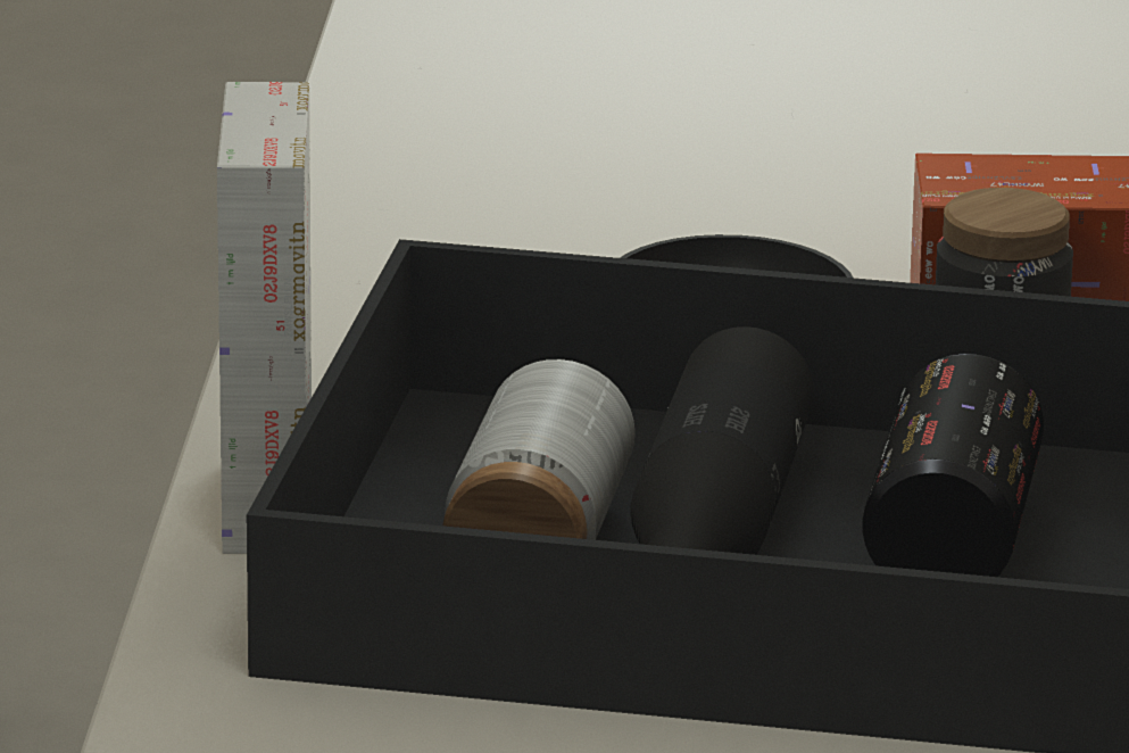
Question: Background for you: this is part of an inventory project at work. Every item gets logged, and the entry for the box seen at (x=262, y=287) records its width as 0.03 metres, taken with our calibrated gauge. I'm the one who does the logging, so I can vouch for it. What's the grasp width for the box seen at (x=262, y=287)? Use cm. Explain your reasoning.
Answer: Actual span ≈ 3.0 cm (your figure)
There's nothing to calculate: the width is 3.0 cm.
